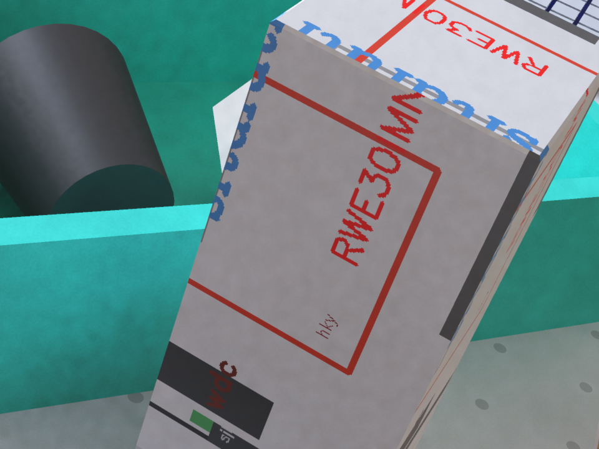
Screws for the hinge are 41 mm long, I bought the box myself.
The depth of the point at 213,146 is 566 mm.
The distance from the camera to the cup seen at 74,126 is 441 mm.
